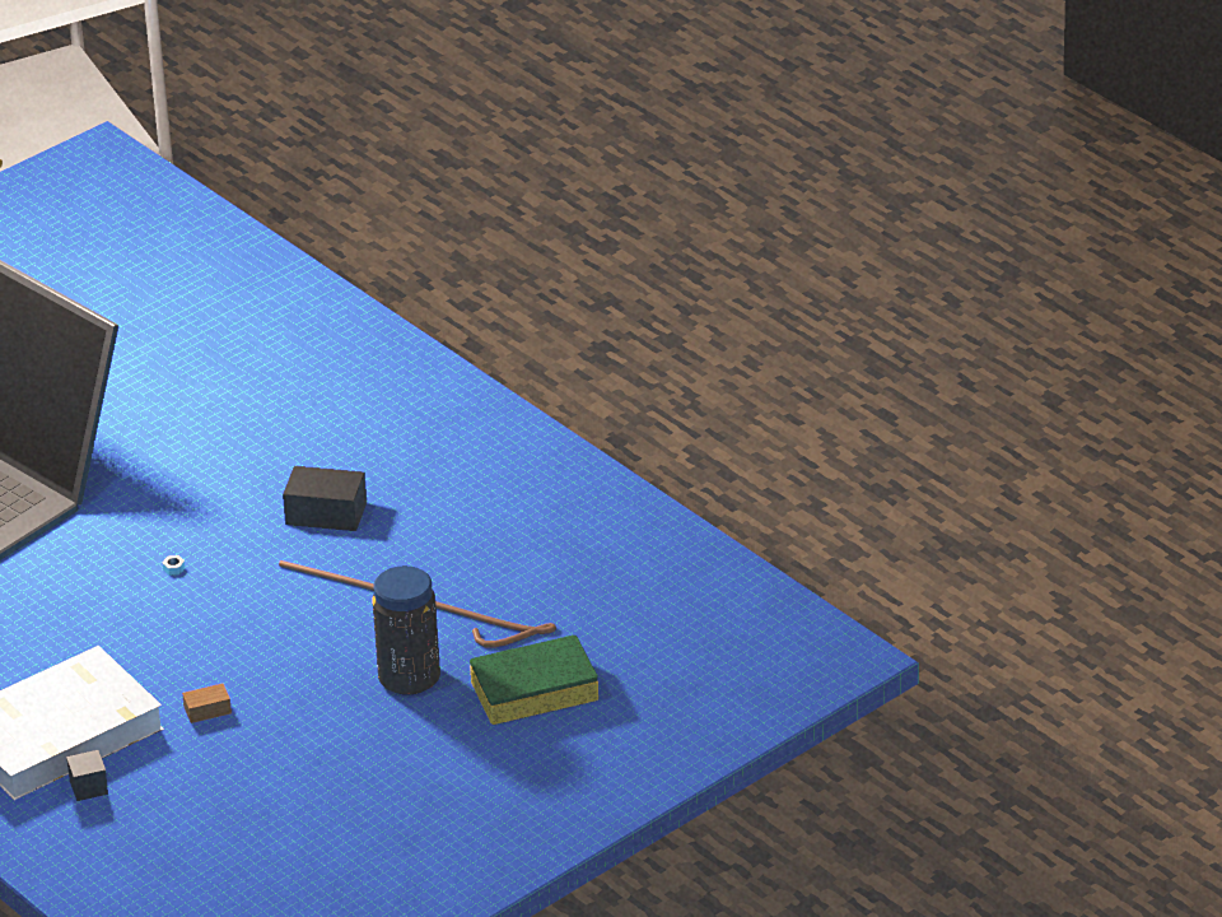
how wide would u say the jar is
The physical width of the jar comes out to 6 cm.
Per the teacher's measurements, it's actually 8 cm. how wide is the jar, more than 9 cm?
No.
